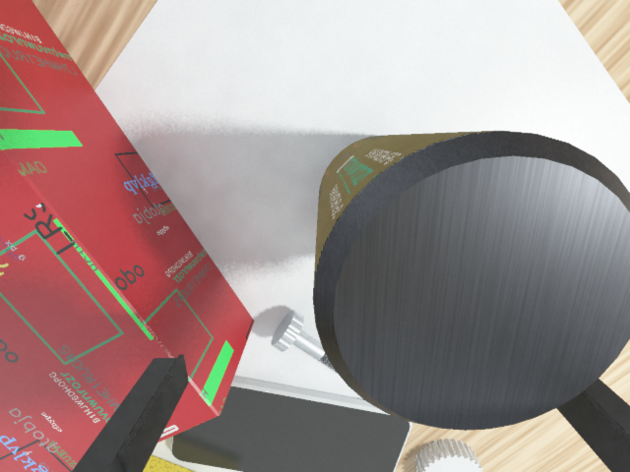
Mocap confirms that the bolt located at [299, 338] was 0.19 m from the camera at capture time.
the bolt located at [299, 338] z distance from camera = 0.19 m
